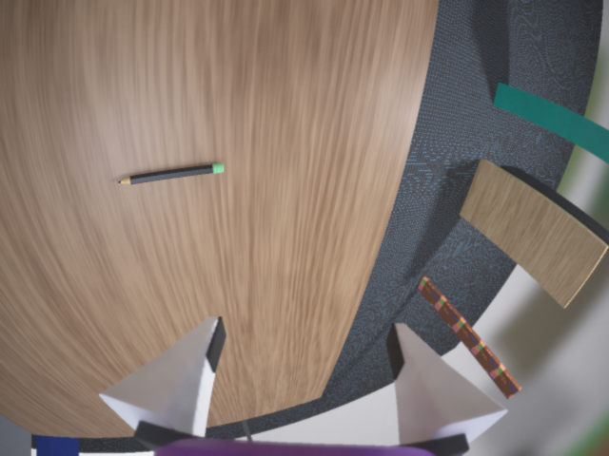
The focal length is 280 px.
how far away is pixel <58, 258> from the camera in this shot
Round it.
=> The camera is 24 cm from pixel <58, 258>.
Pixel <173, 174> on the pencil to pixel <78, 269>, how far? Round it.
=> 18 cm
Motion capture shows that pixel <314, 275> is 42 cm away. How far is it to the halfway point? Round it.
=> That comes to 21 cm.
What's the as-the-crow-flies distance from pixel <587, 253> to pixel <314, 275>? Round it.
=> I get 165 cm.
